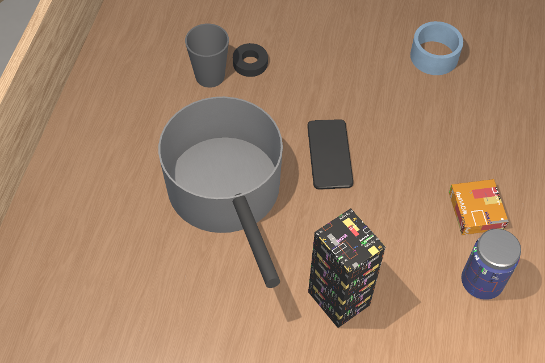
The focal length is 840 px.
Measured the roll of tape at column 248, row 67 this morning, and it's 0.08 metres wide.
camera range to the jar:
1.54 metres.
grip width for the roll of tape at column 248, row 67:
0.08 metres.
